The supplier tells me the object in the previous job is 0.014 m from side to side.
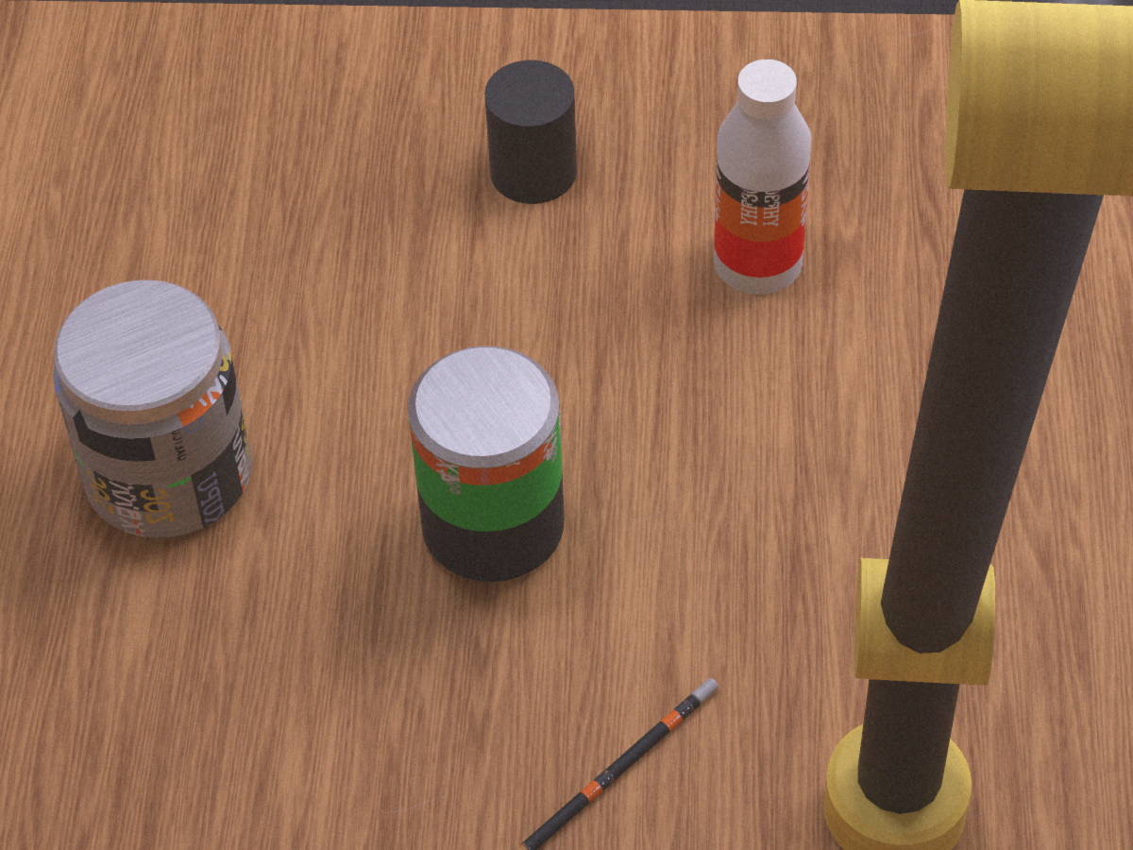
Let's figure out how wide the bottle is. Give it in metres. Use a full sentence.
The width of the bottle is 0.05 m.

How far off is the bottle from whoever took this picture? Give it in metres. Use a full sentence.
The range from the camera to the bottle is 1.43 m.

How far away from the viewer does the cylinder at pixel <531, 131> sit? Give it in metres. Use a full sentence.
The cylinder at pixel <531, 131> is at a depth of 1.5 m.

